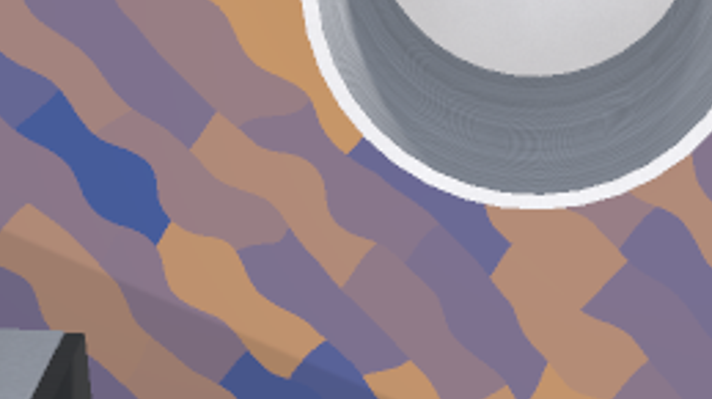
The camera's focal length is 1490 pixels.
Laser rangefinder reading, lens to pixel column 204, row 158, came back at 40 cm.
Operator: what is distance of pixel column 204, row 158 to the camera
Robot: 40 cm
